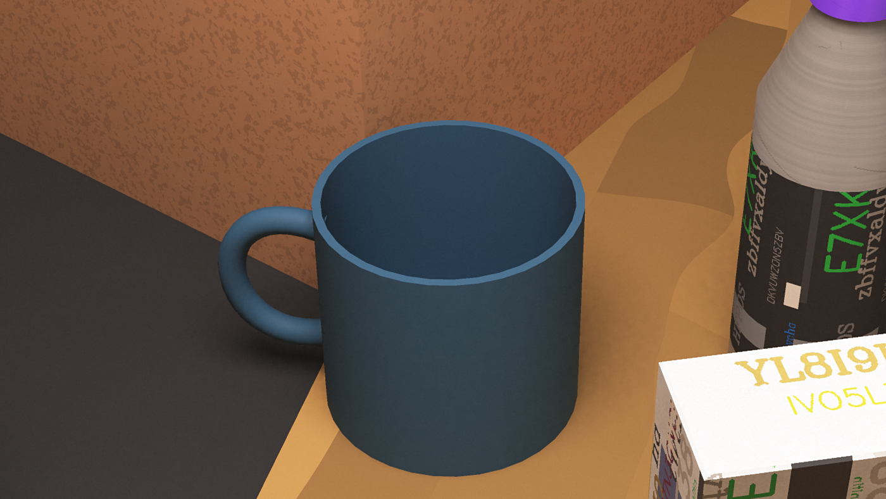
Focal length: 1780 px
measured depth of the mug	57 centimetres.
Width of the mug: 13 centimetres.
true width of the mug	13 centimetres.
